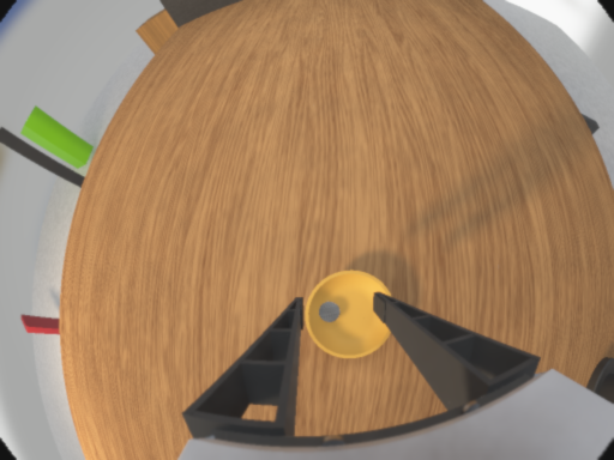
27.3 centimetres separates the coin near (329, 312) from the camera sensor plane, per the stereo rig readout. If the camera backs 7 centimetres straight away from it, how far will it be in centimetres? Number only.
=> 34.3
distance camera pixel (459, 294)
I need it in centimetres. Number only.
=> 25.2
